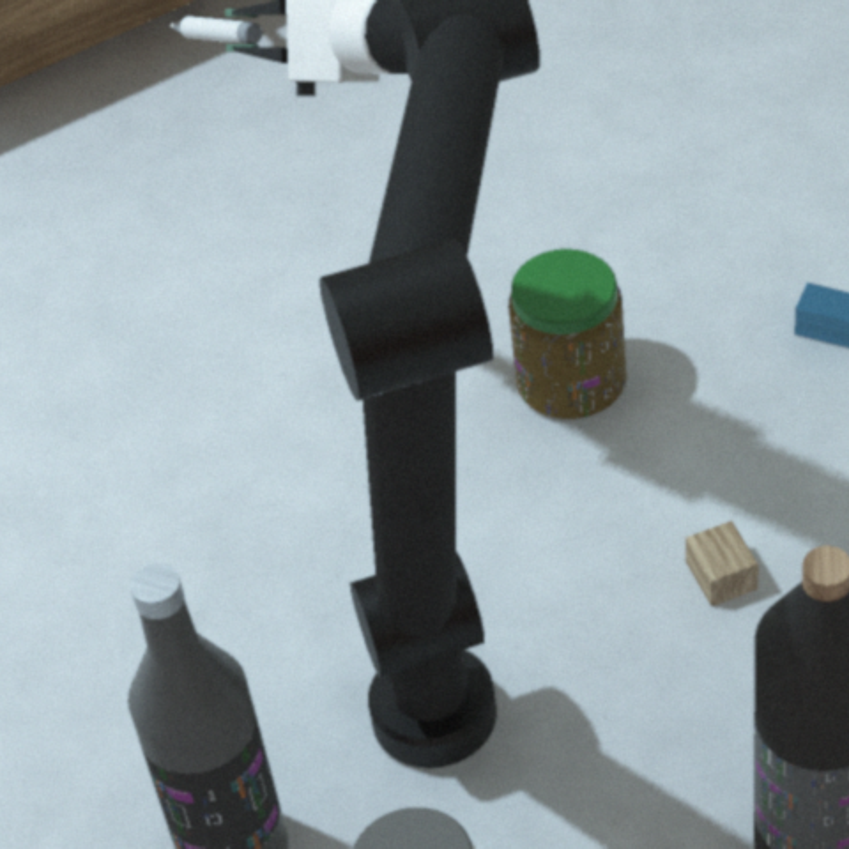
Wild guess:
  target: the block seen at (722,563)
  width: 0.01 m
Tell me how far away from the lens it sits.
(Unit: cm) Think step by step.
Physical size ≈ 4.6 cm
Endpoints: (693, 574), (751, 552)
Apparent size = √((751 − 693)² + (574 − 552)²) = 62 px
Focal length ≈ 2470 px
Depth = focal length × physical size / apparent size = 2470 × 4.6 / 62 = 183.3 cm
